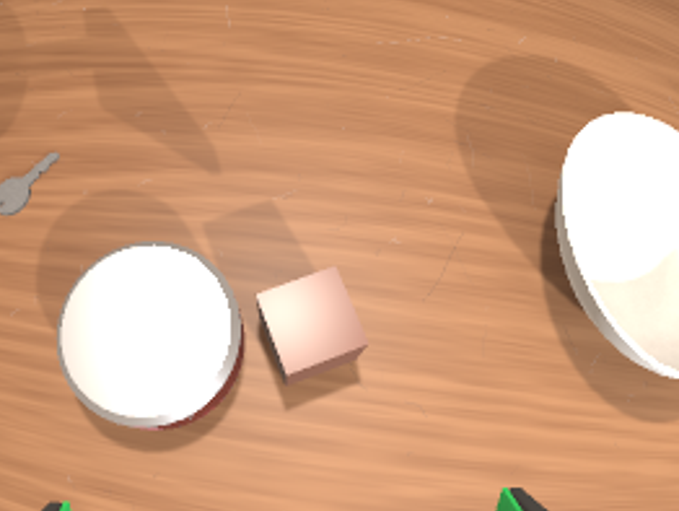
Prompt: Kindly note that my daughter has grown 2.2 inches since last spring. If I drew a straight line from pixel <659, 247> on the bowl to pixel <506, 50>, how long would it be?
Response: 6.5 inches.

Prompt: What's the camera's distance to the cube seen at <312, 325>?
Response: 8.4 inches.

